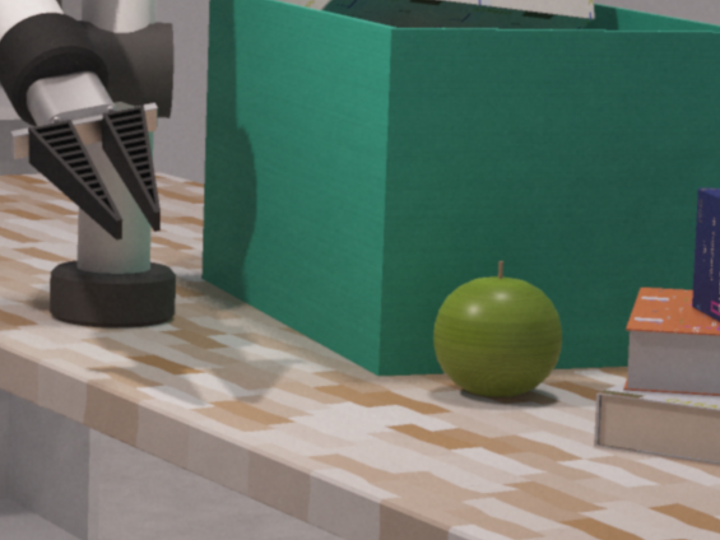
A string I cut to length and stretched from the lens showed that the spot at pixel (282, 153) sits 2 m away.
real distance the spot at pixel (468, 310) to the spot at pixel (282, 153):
0.3 m
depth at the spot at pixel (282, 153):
2 m
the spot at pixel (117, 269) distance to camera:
1.98 m
